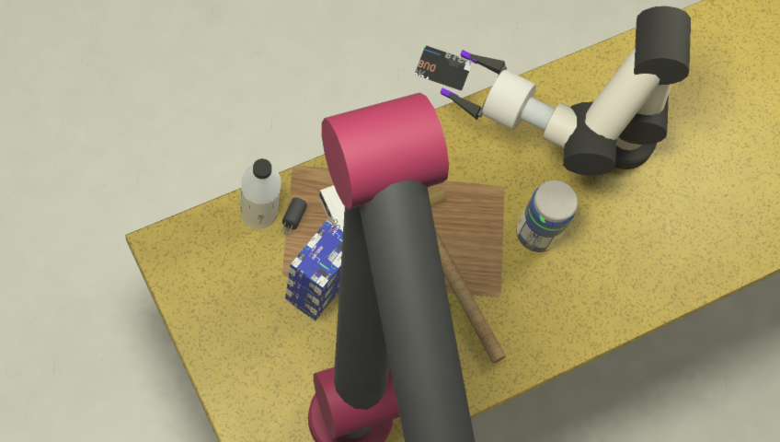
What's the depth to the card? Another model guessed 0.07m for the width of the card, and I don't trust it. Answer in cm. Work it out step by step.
Physical size ≈ 5.3 cm
Edge pixels: (438, 82), (448, 52)
Size in the image = √((448 − 438)² + (82 − 52)²) = 32 px
Focal length ≈ 1390 px
Depth = focal length × physical size / size in the image = 1390 × 5.3 / 32 = 230.2 cm
